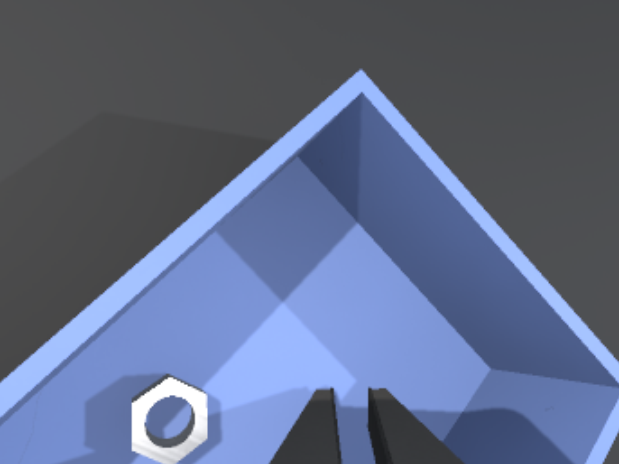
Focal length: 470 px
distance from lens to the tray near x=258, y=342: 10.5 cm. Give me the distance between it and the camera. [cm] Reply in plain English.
10.5 cm from the camera.
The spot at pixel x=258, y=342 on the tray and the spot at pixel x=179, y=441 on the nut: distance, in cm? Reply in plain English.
I get 2.5 cm.
